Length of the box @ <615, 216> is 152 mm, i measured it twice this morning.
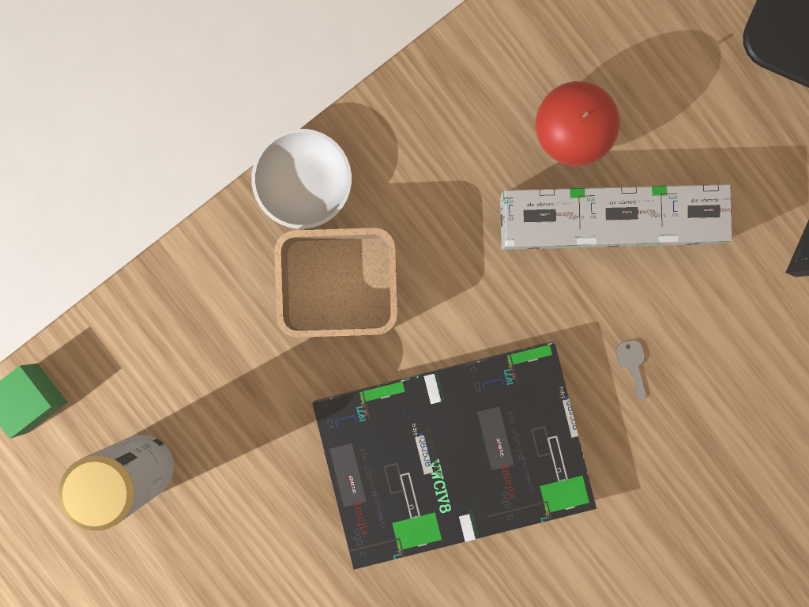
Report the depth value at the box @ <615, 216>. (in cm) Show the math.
Actual size ≈ 15.2 cm (from the question)
Edge pixels: (501, 219), (731, 213)
Size in the image = √((731 − 501)² + (219 − 213)²) = 230 px
Focal length ≈ 1020 px
Distance = focal length × actual size / size in the image = 1020 × 15.2 / 230 = 67.4 cm
